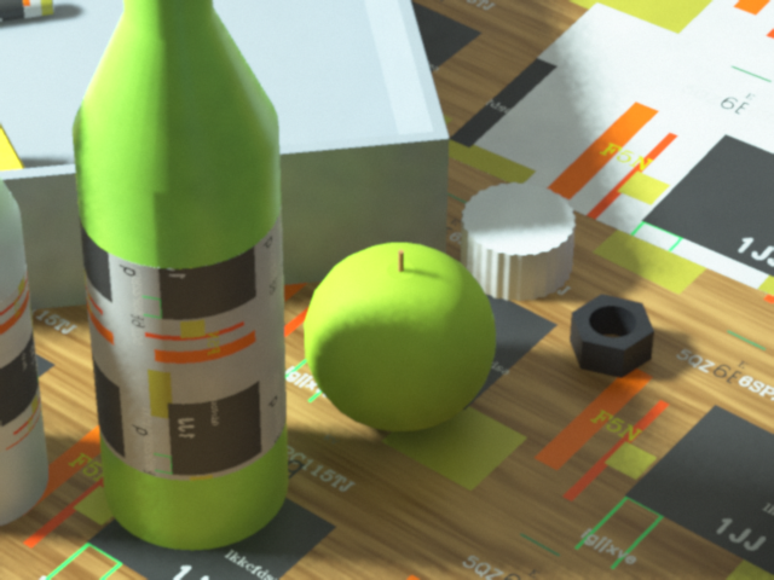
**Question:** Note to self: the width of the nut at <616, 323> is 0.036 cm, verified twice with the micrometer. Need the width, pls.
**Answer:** 0.036 cm can't be right. It looks like about 0.036 m.

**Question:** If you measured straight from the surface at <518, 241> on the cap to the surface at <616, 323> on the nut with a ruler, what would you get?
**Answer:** ~0.057 m.

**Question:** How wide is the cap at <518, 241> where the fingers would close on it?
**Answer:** ~0.05 m.

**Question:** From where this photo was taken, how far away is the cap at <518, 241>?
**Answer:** ~1.178 m.

